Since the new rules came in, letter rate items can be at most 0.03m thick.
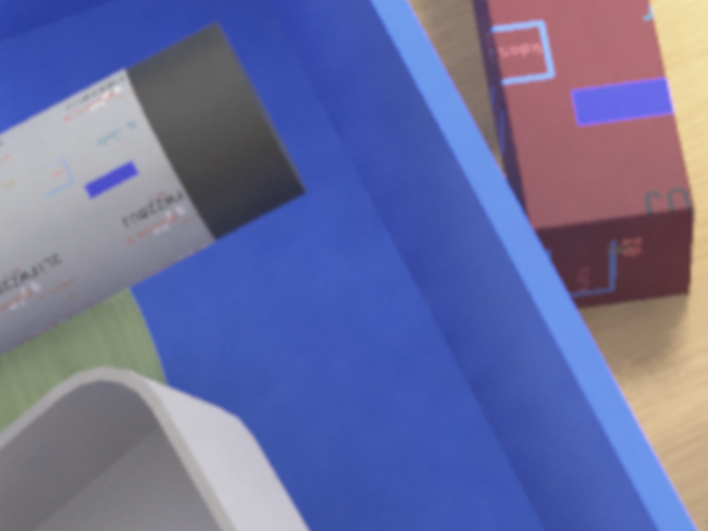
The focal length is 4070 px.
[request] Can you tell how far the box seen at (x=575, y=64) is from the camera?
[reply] Approximately 1.72m
